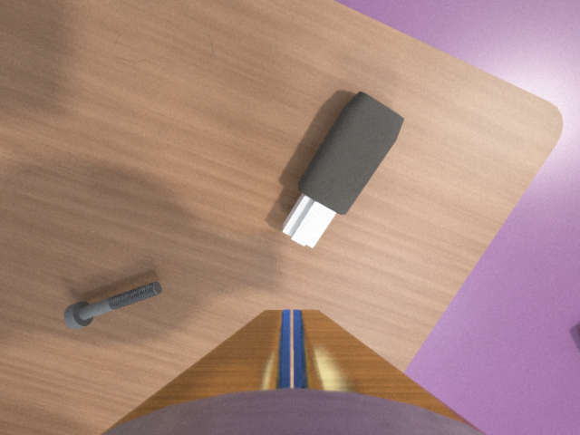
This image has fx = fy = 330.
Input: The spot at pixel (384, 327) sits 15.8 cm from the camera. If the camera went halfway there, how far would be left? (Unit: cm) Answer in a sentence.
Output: Going by the figure you gave, it's 7.9 cm.
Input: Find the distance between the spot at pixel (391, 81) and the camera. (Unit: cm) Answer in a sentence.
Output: The depth is 12 cm.
